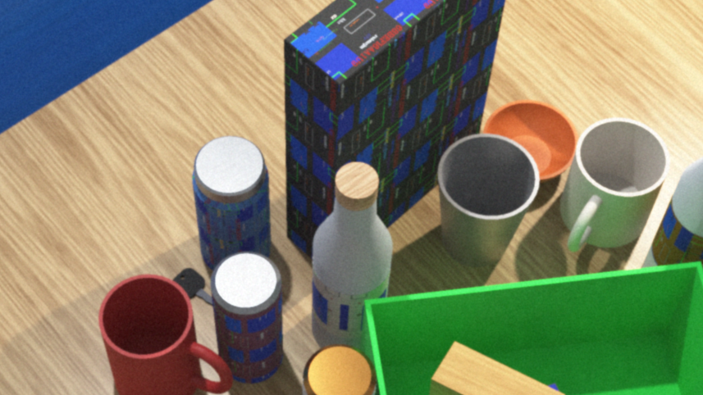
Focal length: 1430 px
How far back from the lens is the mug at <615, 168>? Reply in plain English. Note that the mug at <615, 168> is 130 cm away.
The camera is 130 cm from the mug at <615, 168>.
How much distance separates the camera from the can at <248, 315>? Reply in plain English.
The camera is 108.2 cm from the can at <248, 315>.
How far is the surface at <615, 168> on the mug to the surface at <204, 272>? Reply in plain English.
38.3 cm
